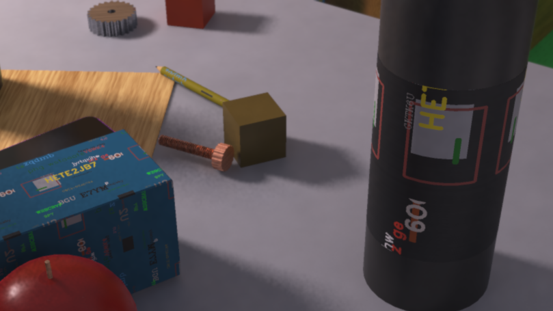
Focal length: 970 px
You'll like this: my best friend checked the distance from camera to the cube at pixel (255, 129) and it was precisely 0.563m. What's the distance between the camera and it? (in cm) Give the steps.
Distance from the camera = 56.3 cm (your figure)
So the depth is 56.3 cm.
